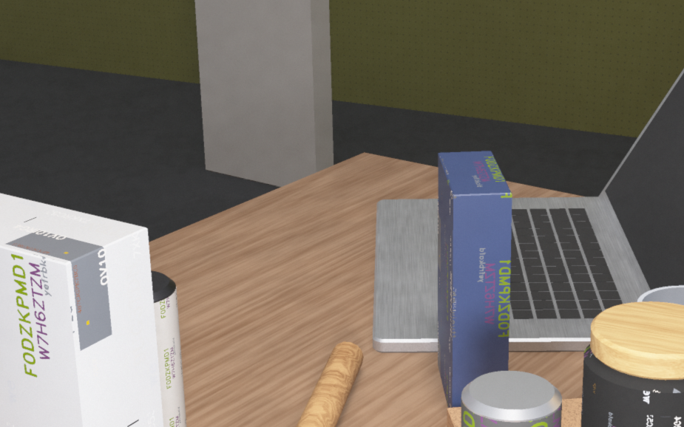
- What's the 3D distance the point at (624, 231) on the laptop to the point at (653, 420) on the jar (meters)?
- 0.548 m
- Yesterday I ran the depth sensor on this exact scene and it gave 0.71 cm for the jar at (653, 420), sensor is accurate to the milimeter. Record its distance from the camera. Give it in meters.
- I think there's been a mix-up: it looks like 0.712 m, not 0.71 cm.
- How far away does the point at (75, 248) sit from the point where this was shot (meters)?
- 0.687 m
